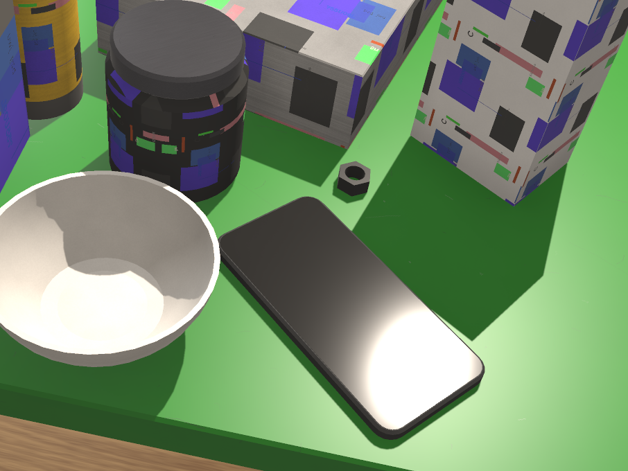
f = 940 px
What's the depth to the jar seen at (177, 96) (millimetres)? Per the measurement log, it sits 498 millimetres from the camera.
That's 498 millimetres.
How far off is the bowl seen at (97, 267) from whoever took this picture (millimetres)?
The depth is 518 millimetres.
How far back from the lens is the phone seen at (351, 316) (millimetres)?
Depth: 513 millimetres.
